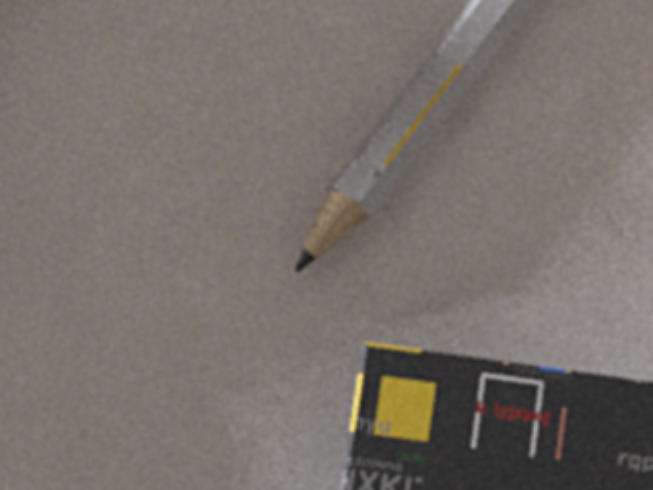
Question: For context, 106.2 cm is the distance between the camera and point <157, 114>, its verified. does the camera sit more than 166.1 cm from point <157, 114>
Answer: No

